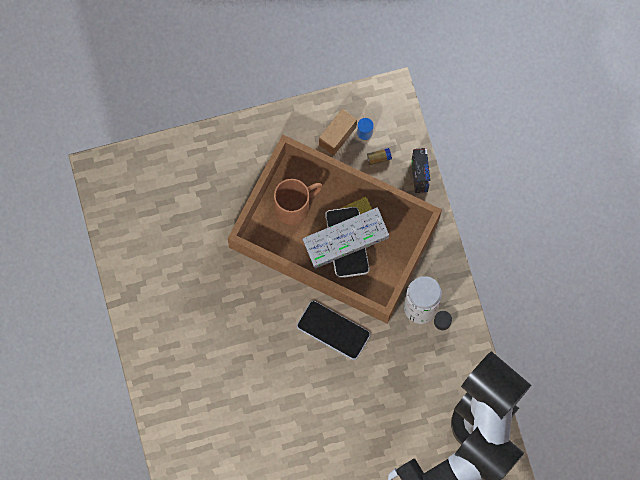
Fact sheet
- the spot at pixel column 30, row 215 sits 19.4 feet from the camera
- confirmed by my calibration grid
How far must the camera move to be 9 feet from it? Going by the figure you gave, it's 10.4 feet.
